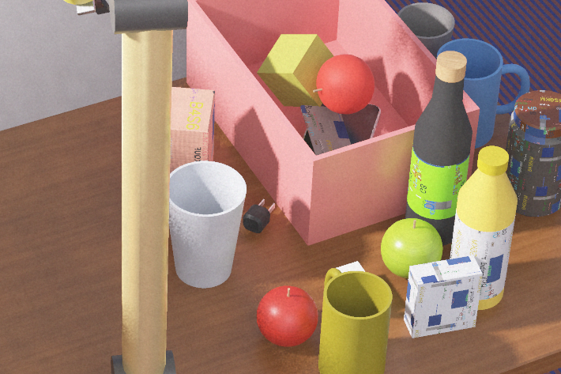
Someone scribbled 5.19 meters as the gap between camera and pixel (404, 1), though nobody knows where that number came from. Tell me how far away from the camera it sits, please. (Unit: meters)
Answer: Somewhere near 3.82 meters.
